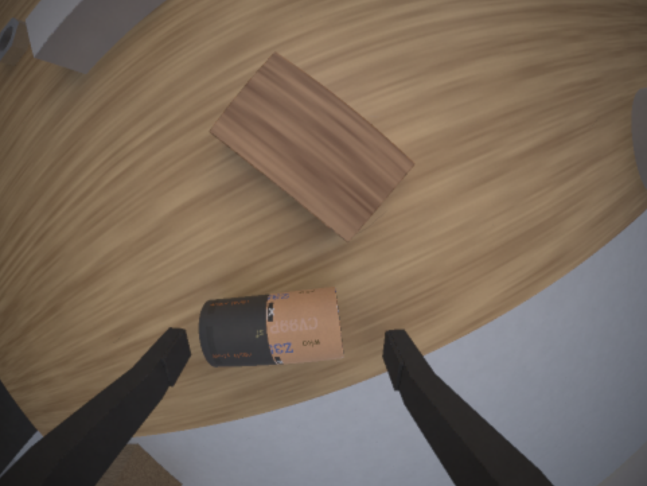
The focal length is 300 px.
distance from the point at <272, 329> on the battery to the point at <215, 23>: 15cm.
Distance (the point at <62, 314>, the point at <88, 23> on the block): 18cm.
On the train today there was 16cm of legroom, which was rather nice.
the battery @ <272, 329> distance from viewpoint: 11cm.
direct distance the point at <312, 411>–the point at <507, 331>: 79cm.
